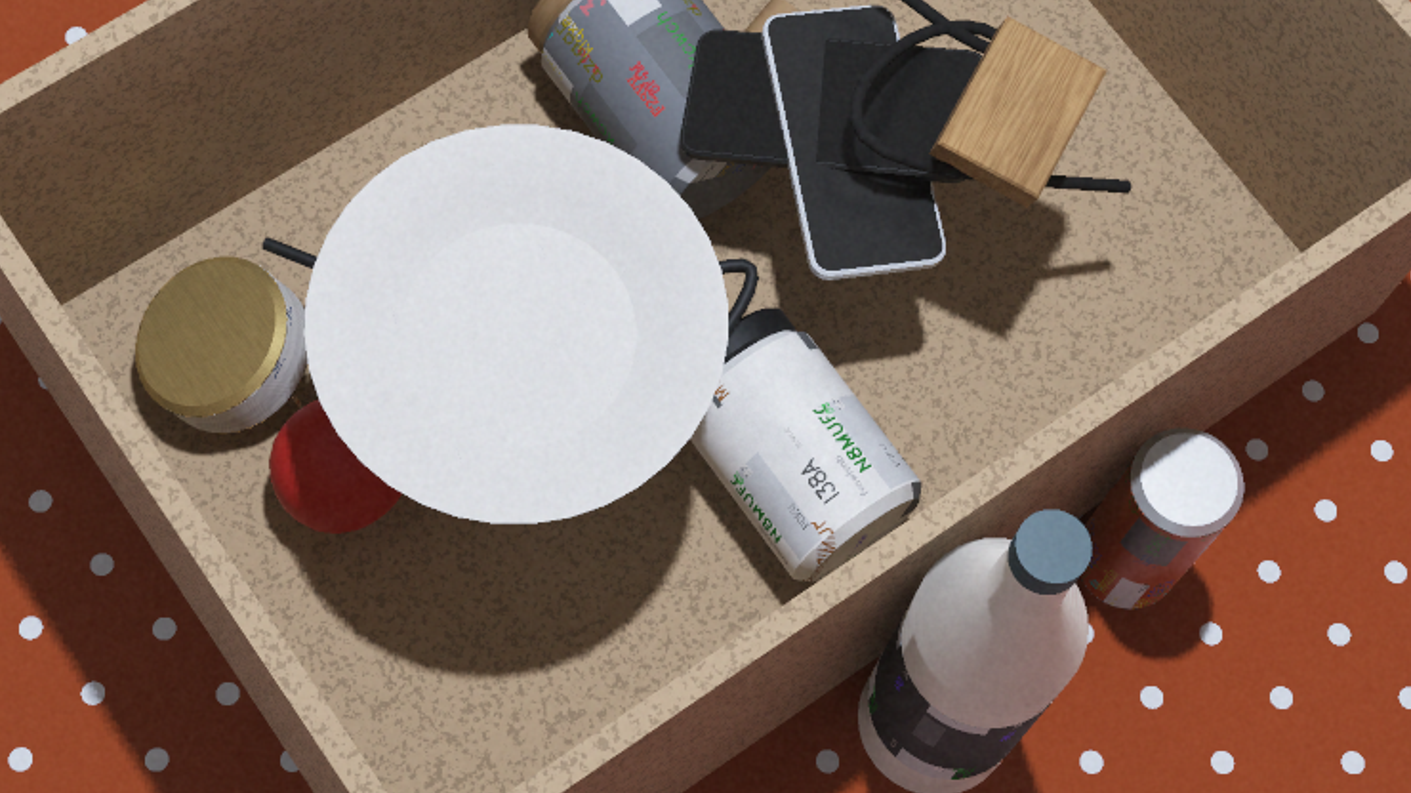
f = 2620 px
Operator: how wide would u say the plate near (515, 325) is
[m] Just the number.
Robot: 0.19
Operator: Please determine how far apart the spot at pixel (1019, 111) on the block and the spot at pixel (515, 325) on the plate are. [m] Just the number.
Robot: 0.26
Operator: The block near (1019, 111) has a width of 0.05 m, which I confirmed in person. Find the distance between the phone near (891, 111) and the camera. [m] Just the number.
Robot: 1.18
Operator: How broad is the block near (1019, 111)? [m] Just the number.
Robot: 0.05
